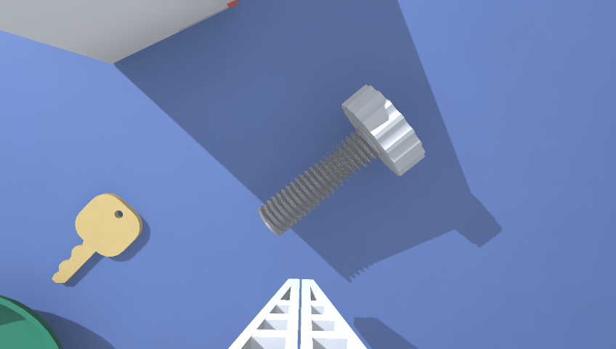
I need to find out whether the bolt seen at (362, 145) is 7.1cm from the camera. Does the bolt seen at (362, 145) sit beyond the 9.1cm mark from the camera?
yes

